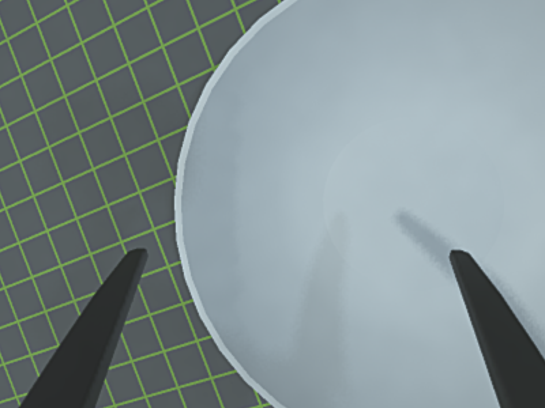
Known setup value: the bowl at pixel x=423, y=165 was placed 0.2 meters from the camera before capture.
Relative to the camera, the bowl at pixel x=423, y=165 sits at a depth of 0.2 meters.
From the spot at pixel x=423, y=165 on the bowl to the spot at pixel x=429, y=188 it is 0.011 meters.
